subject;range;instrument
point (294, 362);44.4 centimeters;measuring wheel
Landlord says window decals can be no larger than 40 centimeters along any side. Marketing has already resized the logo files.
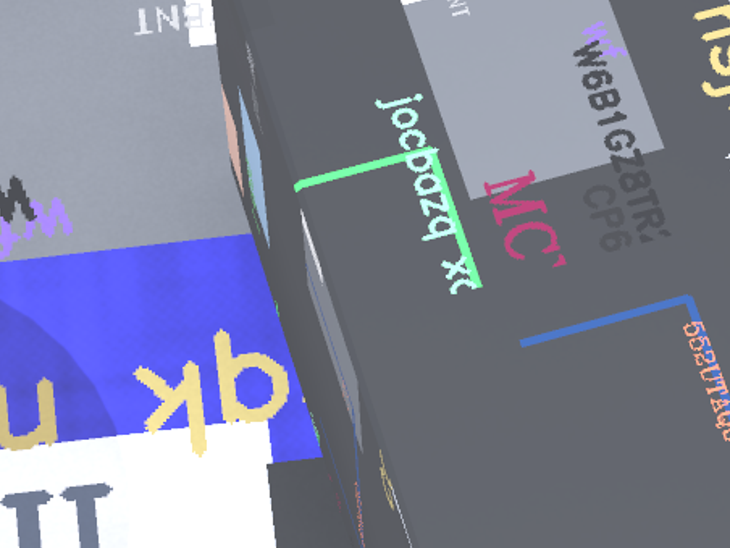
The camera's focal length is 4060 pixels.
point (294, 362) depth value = 44.4 centimeters.
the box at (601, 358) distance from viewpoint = 38.2 centimeters.
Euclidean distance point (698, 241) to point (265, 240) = 6.6 centimeters.
